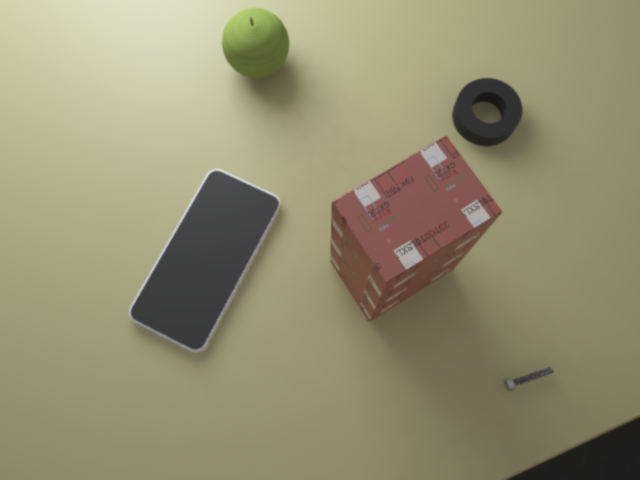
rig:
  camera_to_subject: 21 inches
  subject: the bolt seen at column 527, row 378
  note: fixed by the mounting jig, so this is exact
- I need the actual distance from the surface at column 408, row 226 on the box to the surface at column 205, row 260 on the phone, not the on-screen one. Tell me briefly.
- 9 inches
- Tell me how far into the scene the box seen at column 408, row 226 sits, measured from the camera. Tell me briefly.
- 16 inches.
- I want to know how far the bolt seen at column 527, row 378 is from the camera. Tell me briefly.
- Using the given value, 21 inches.
